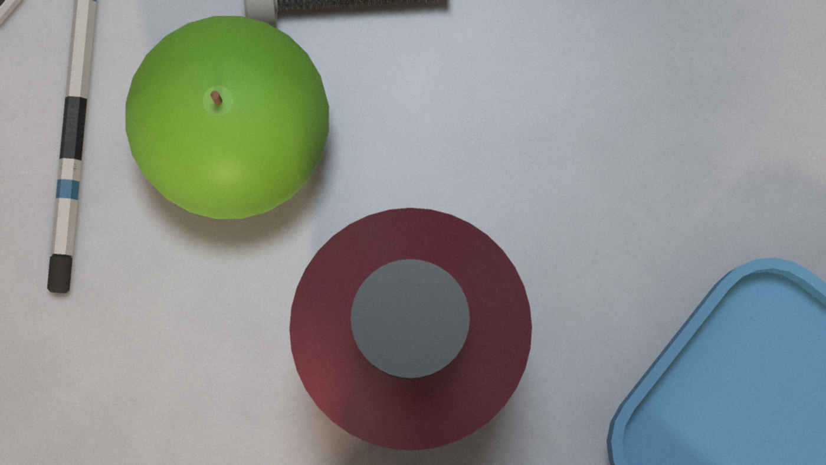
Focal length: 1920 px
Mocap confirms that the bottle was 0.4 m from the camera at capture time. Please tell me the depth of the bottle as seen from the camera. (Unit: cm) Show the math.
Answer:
Distance ≈ 40.0 cm (from the question)
Answer: 40.0 cm
